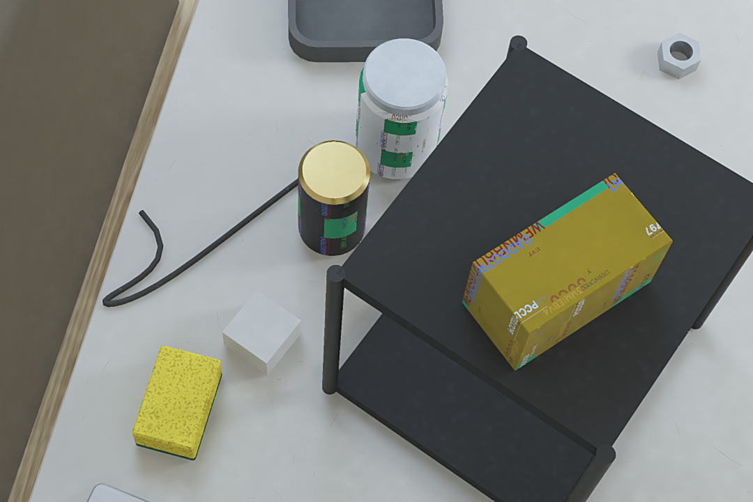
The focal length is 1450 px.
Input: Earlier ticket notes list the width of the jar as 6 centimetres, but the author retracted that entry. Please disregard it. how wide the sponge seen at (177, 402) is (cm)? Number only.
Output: 6
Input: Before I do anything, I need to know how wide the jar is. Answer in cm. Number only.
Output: 8
